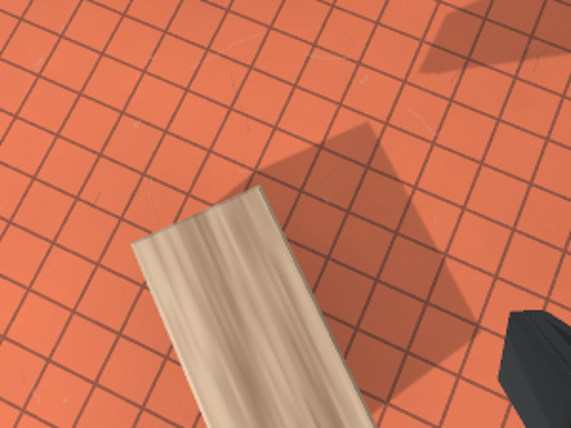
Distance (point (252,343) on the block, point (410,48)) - 102 millimeters
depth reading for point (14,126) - 197 millimeters
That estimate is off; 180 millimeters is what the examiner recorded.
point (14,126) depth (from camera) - 180 millimeters
